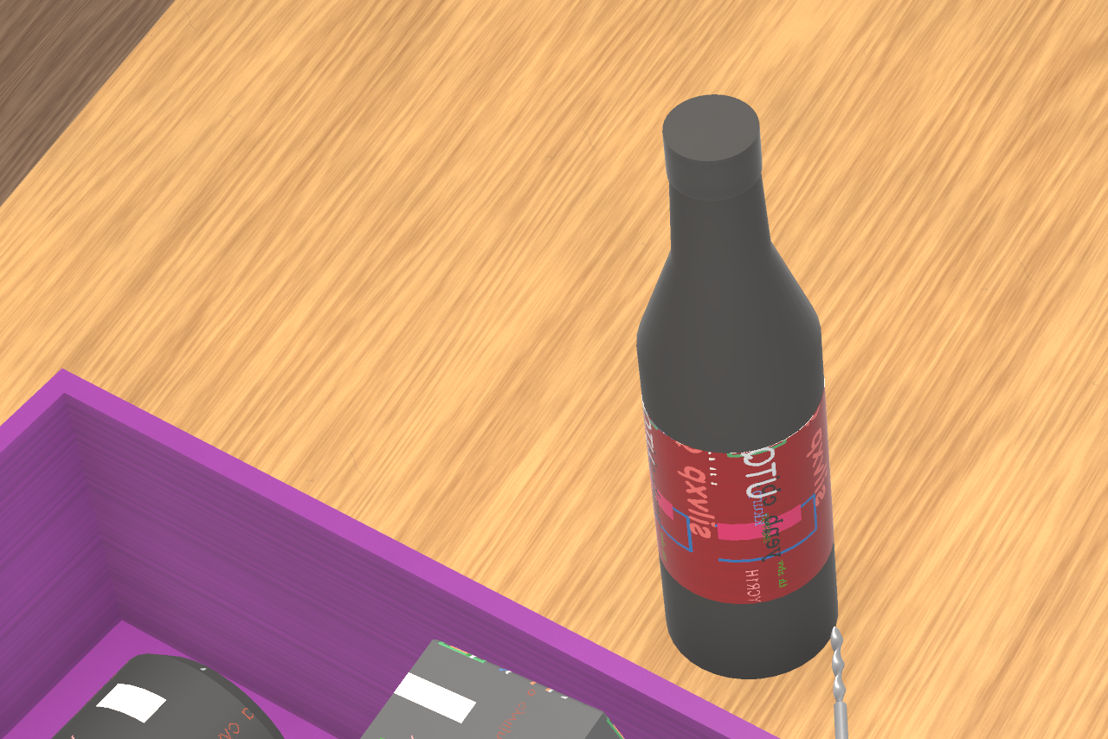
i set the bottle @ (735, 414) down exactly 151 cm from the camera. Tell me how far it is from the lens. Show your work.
Distance from the camera = 151.0 cm (given)
So the depth is 151.0 cm.
